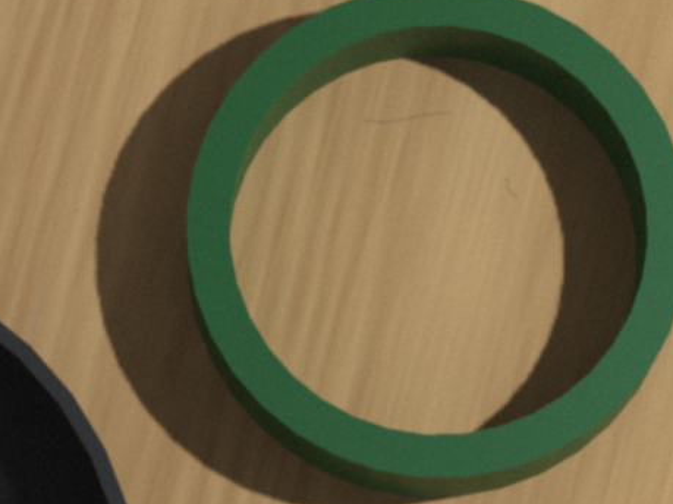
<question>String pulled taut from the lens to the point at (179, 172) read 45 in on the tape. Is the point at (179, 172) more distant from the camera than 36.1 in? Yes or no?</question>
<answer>Yes</answer>
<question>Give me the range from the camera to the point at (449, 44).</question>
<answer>About 44.8 in</answer>
